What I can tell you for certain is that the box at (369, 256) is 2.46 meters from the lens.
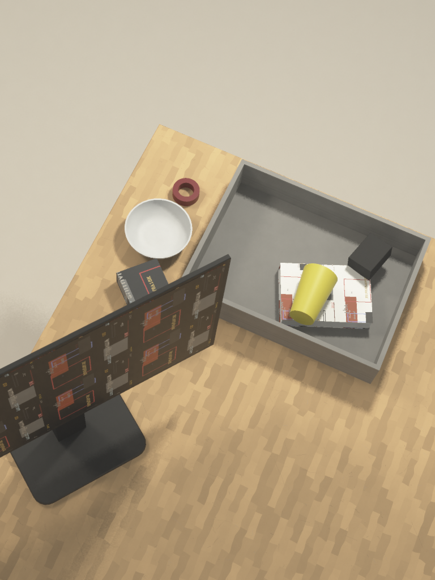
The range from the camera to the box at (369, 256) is 2.46 meters.
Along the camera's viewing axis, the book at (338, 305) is 2.45 meters out.
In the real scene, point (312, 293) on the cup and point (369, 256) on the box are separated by 0.2 meters, point to point.
